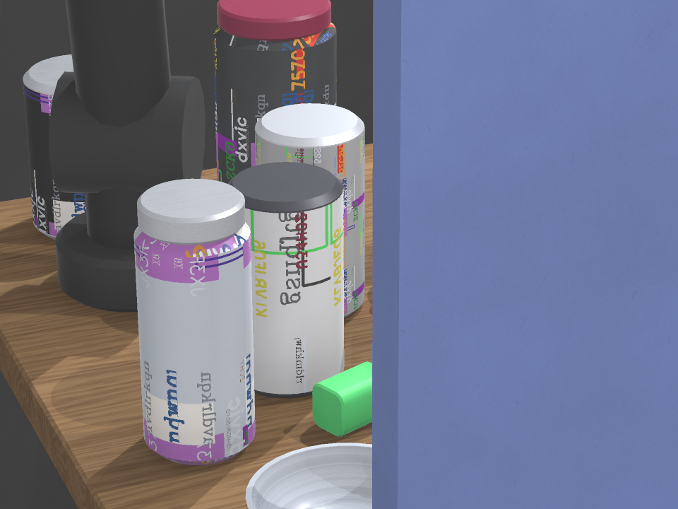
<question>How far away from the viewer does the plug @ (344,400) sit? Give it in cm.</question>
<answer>About 113.8 cm.</answer>
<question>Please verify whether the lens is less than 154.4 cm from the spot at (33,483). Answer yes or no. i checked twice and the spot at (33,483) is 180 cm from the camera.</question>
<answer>No.</answer>
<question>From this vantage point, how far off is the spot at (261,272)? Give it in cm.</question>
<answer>About 115 cm.</answer>
